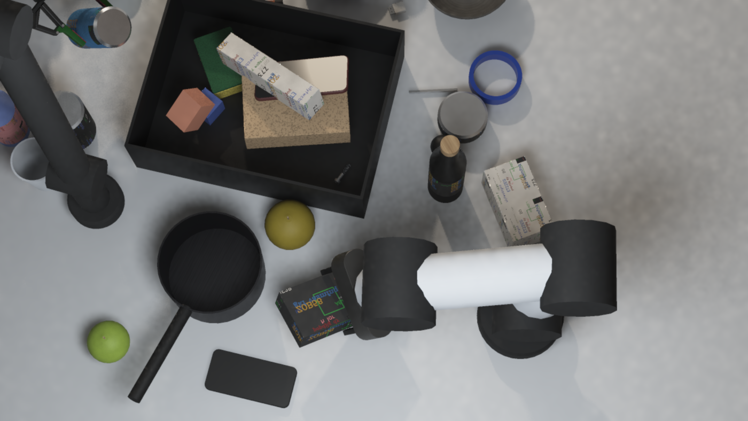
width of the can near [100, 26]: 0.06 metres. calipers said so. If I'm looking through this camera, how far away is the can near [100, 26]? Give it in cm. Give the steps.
True size = 6.0 cm (your figure)
Edge pixels: (98, 8), (99, 48)
Apparent size = sqrt((99 - 98)**2 + (48 - 8)**2) = 40 px
Focal length ~ 1470 px
Distance from the camera = focal length * true size / apparent size = 1470 * 6.0 / 40 = 220.5 cm
